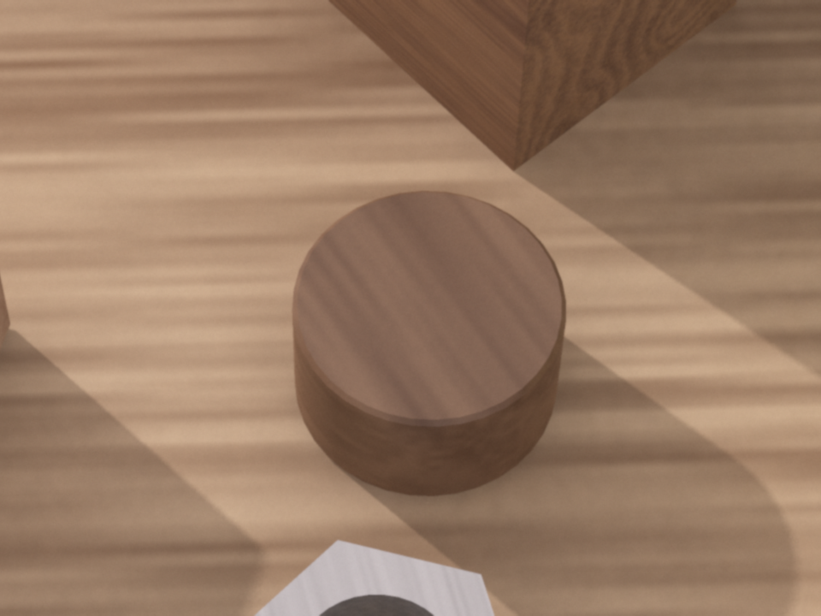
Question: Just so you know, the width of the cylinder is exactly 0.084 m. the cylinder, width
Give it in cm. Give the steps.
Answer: True span ~ 8.4 cm (given)
Answer: 8.4 cm
